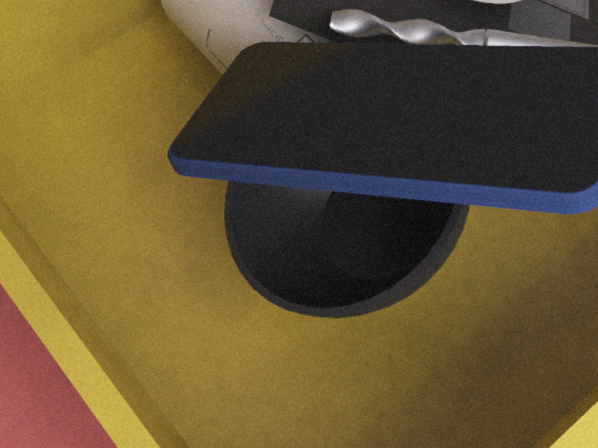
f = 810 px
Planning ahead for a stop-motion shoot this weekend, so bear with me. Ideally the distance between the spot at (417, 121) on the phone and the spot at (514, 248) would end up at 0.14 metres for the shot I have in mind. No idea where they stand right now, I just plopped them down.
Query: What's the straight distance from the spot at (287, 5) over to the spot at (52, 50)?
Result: The distance is about 0.139 metres.
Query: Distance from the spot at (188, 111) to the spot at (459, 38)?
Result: ~0.15 metres
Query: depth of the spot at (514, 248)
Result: I'd estimate 0.361 metres.
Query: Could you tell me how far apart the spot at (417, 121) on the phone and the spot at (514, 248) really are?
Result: That's roughly 0.131 metres.
